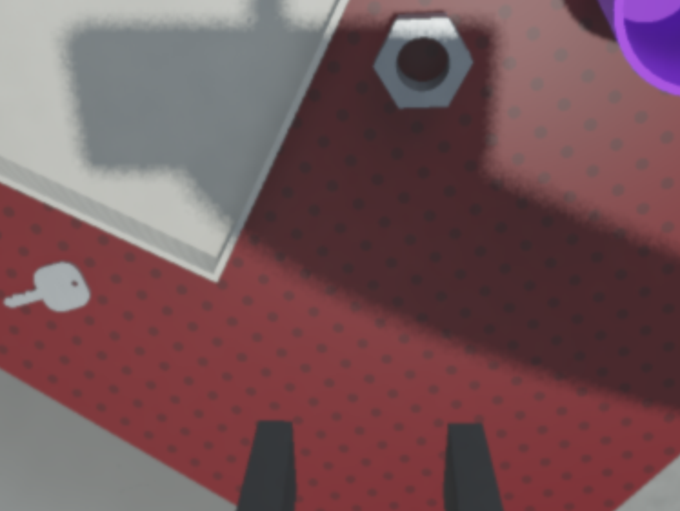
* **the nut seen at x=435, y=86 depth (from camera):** 37.8 centimetres.
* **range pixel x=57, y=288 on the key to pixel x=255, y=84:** 16.4 centimetres.
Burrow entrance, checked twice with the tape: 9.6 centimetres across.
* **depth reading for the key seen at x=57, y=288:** 45.5 centimetres.
